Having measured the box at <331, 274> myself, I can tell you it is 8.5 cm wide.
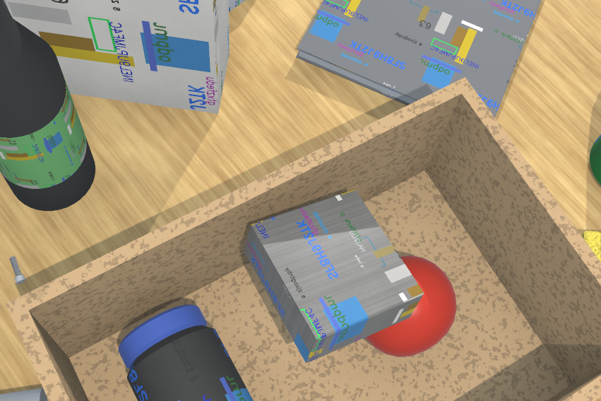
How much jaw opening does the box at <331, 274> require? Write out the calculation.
Physical span = 8.5 cm (your figure)
Answer: 8.5 cm
